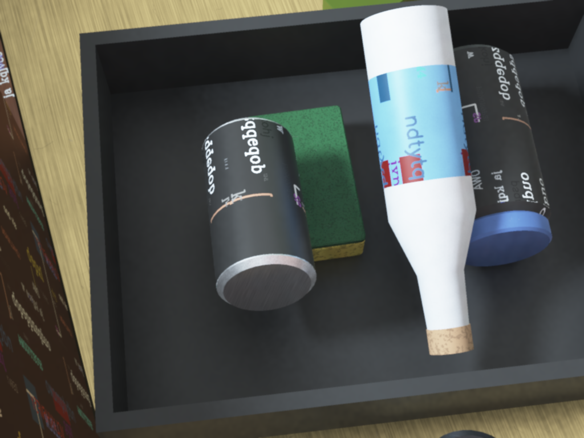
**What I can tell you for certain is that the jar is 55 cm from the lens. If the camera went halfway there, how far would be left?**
27.5 cm

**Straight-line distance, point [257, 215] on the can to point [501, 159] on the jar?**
approx. 14 cm

